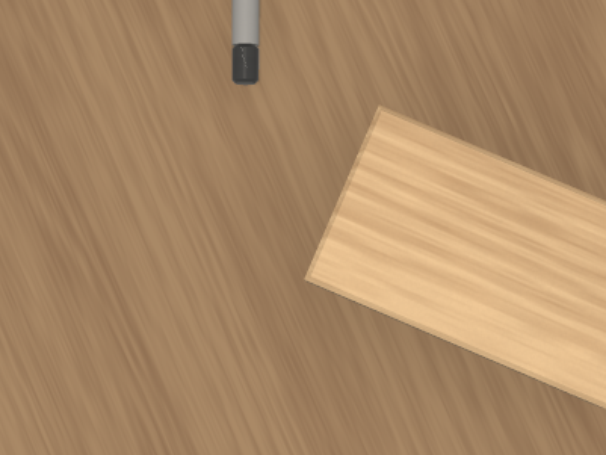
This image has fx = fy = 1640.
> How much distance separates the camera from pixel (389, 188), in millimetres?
451 mm.
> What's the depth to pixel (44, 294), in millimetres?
485 mm.
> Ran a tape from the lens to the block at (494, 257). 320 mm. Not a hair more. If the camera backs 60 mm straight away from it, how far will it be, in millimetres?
380 mm.
